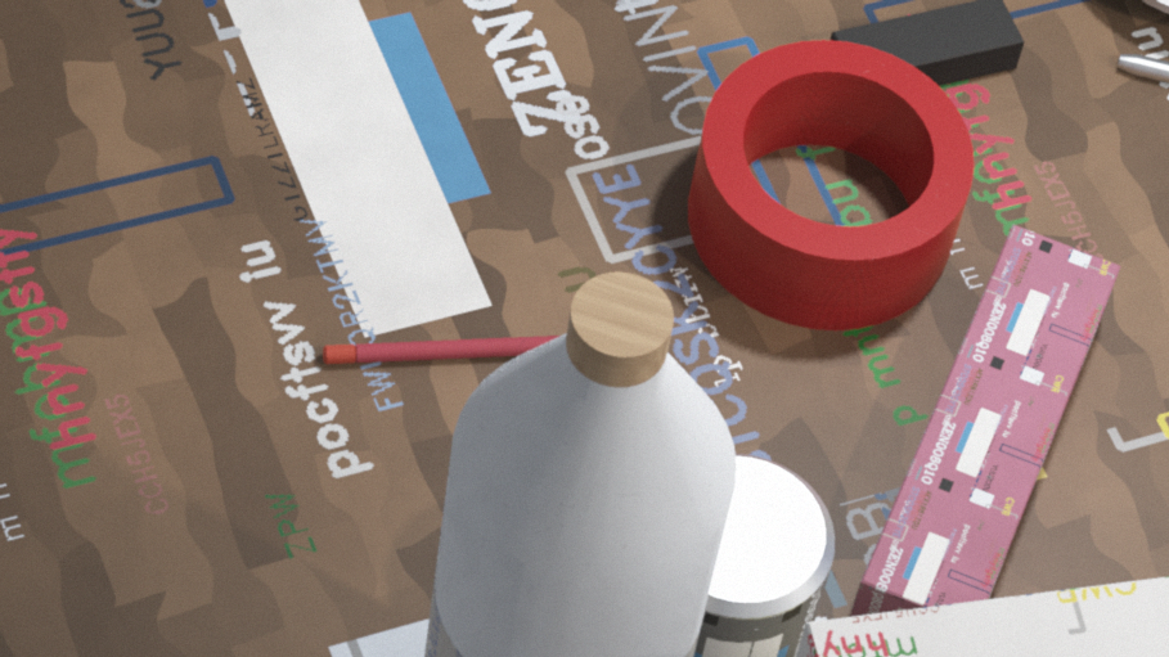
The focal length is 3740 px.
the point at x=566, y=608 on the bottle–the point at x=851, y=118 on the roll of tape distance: 422 mm
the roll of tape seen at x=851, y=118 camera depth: 1508 mm
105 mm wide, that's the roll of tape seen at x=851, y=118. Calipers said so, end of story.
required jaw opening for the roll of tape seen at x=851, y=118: 105 mm
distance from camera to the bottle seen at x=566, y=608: 1139 mm
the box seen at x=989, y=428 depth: 1418 mm
